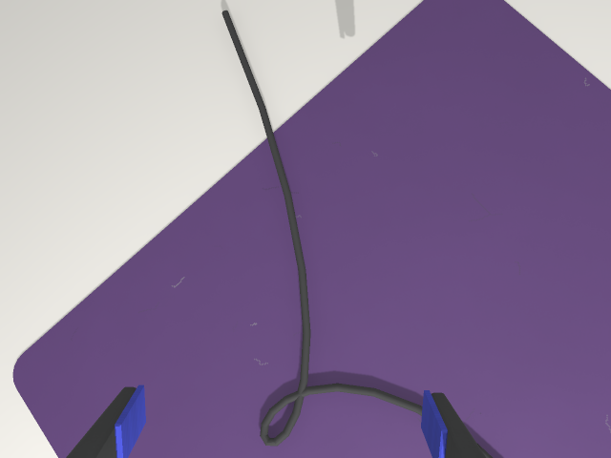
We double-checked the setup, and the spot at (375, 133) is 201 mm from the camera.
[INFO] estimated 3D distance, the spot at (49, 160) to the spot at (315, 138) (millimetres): 120
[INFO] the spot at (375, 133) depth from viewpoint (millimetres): 201
